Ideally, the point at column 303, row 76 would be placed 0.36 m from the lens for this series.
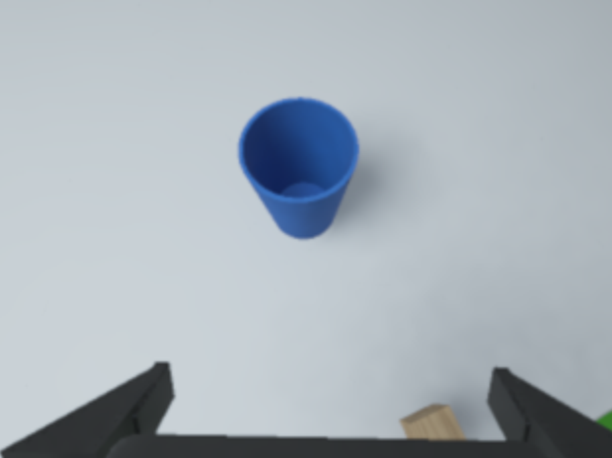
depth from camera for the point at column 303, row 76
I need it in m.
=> 0.407 m
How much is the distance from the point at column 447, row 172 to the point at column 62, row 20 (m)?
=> 0.414 m
